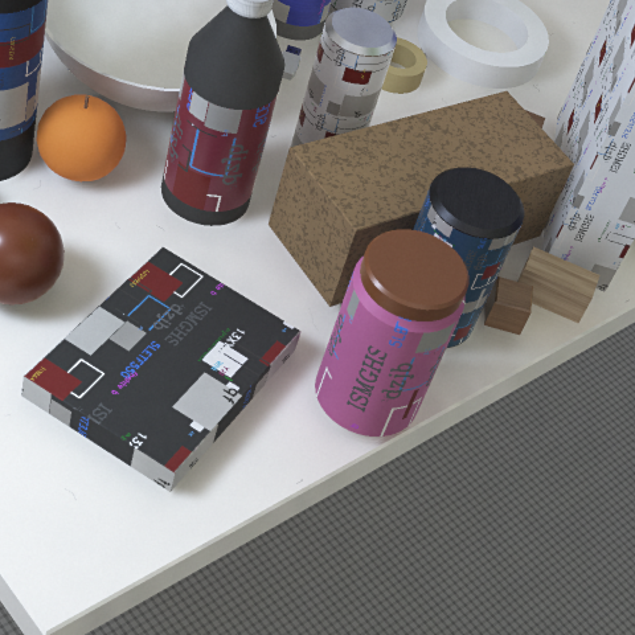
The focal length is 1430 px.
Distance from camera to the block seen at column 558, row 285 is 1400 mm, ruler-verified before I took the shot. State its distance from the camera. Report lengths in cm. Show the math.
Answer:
Depth ≈ 140.0 cm (from the question)
No estimate is needed, so the answer is 140.0 cm.
